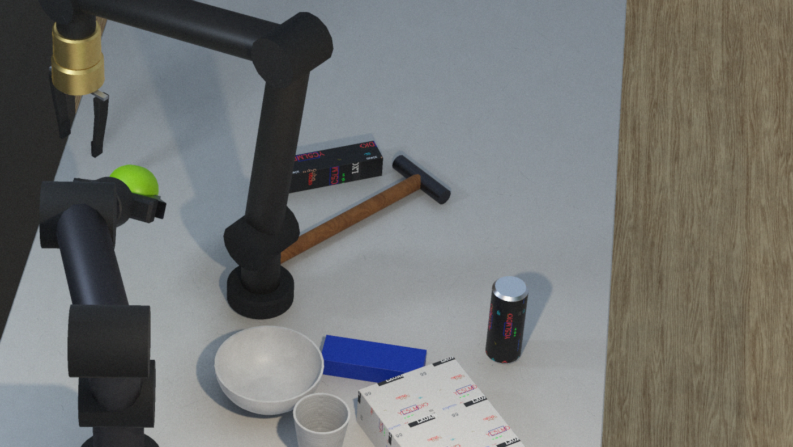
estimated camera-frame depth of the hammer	376 centimetres
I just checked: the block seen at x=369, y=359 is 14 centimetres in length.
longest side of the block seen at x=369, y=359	14 centimetres
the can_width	5 centimetres
